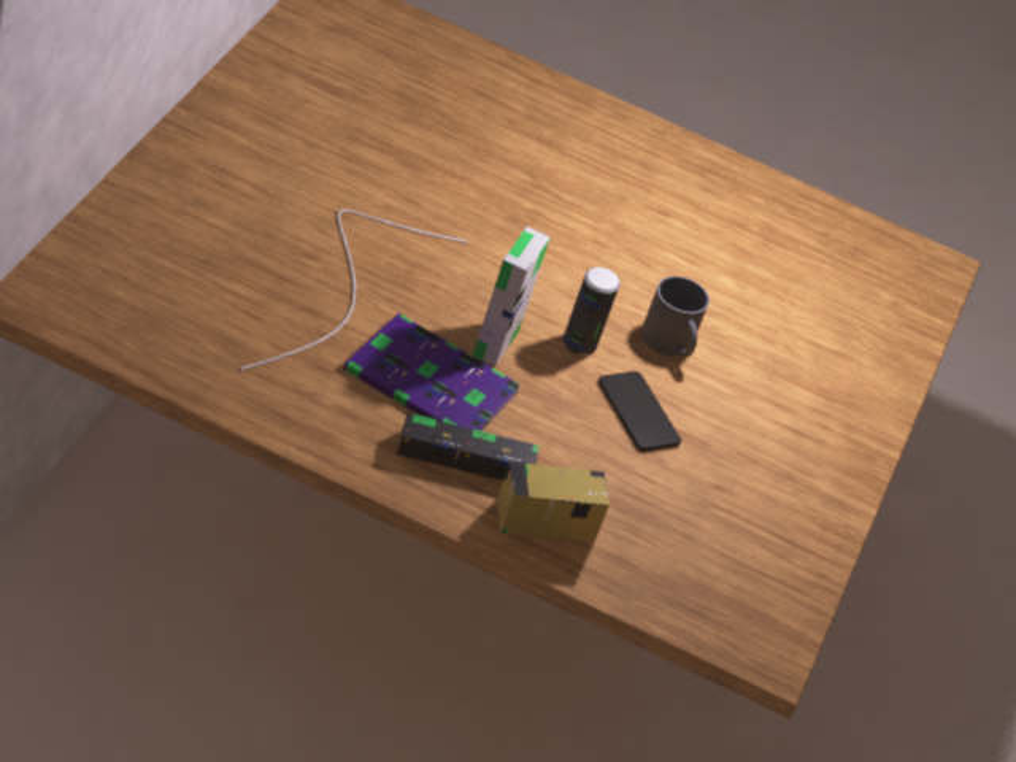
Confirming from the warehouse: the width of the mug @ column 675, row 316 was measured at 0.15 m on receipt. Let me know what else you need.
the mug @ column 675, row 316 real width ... 0.15 m.
